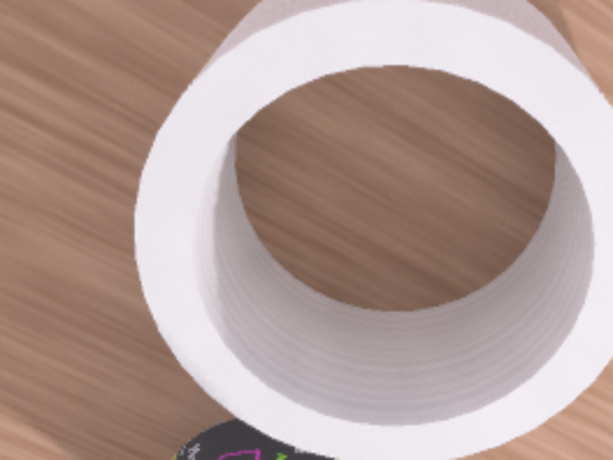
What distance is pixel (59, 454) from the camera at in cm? 25.3 centimetres.
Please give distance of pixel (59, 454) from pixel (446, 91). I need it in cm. 15.2 centimetres.
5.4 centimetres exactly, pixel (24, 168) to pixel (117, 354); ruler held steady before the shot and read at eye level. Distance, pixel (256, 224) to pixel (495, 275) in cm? 6.1 centimetres.
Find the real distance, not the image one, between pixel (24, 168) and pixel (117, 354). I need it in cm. 5.4 centimetres.
